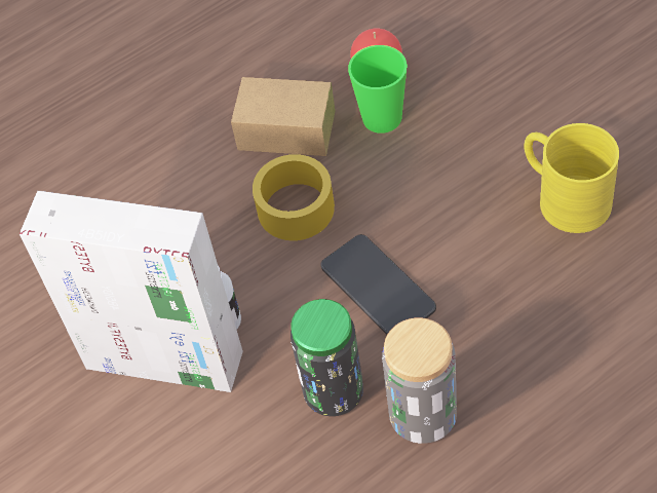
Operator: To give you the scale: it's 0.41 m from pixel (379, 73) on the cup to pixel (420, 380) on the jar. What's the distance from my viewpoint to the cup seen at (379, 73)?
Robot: 1.41 m
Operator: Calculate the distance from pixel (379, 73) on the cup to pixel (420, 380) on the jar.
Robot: 0.41 m
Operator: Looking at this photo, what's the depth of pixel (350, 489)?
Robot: 1.2 m
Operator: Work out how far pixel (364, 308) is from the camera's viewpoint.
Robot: 1.29 m
